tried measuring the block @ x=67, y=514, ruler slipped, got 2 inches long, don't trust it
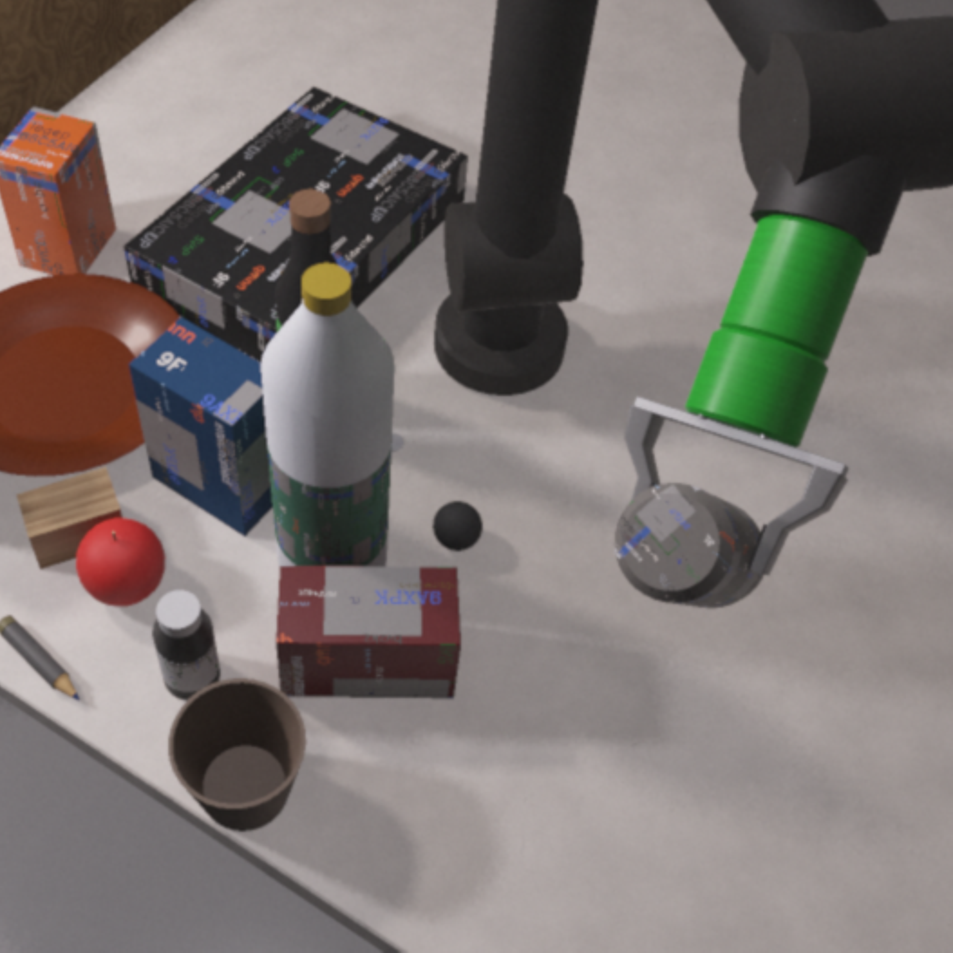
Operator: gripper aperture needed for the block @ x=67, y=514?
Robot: about 2 inches
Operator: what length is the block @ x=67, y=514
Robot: about 2.9 inches
